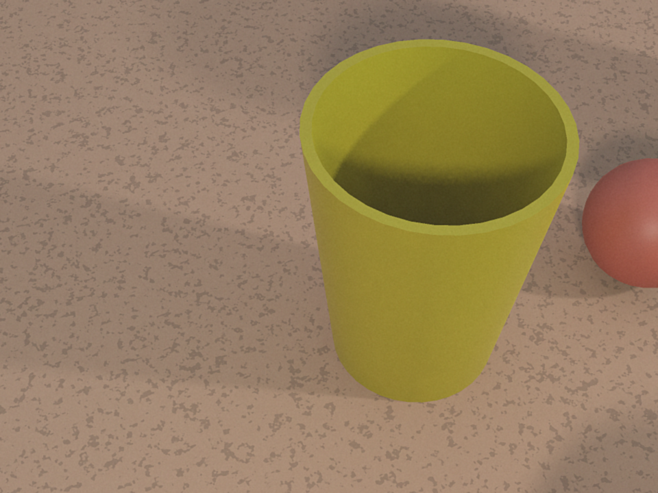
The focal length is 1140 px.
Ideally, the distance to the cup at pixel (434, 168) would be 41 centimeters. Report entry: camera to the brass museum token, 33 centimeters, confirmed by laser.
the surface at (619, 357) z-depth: 34.6 centimeters
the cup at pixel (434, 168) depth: 33.1 centimeters
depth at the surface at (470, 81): 30.8 centimeters
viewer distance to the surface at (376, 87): 30.8 centimeters
